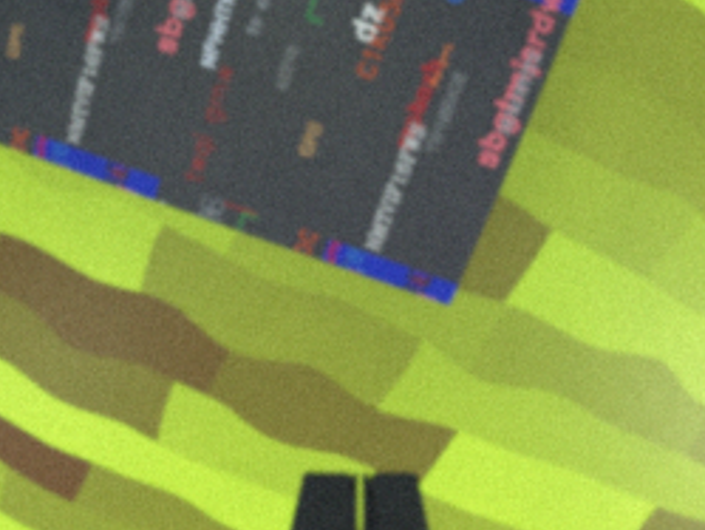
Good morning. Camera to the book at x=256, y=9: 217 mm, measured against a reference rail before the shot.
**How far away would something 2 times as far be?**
434 mm

